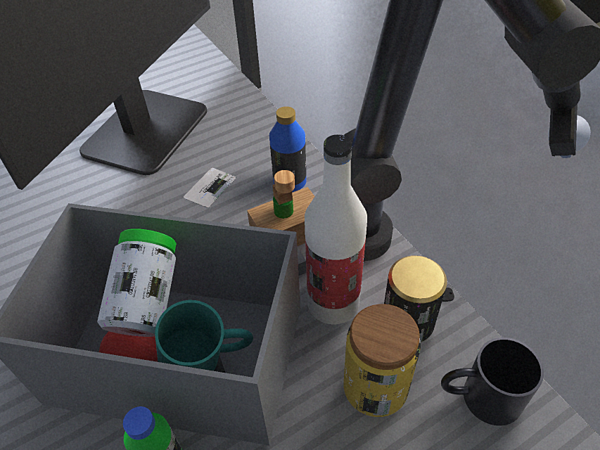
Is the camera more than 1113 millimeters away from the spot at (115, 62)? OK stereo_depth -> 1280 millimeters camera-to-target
yep
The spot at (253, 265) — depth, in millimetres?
1003
